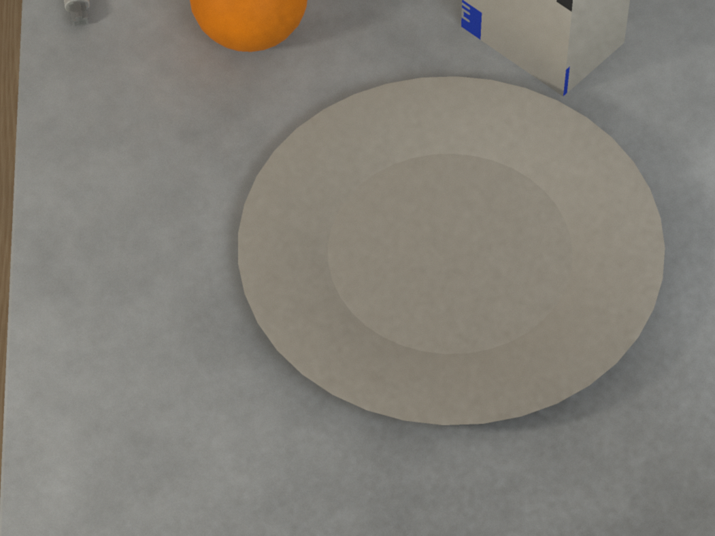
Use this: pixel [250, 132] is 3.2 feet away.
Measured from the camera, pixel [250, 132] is 3.2 feet away.
